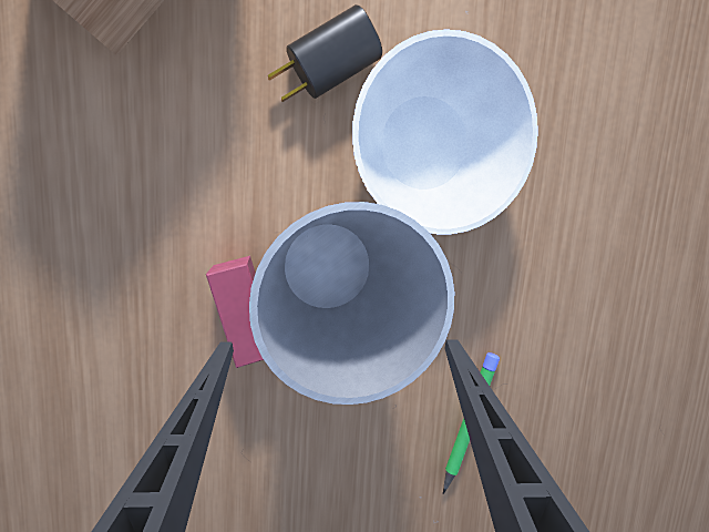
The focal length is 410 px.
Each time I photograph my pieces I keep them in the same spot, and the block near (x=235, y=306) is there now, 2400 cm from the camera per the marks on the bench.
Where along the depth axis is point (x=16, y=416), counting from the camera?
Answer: 23.7 cm.
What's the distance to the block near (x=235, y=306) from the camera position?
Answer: About 22 cm, going by the photo. Is 2400 cm a typo?
